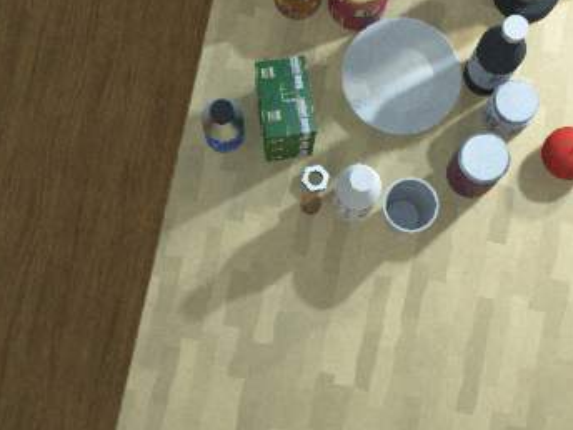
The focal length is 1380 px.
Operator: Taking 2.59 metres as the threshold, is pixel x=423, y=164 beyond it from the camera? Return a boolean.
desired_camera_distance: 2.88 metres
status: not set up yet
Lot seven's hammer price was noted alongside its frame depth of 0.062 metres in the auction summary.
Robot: False.
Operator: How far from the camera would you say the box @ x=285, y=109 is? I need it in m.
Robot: Along the camera's viewing axis, the box @ x=285, y=109 is 1.72 metres out.
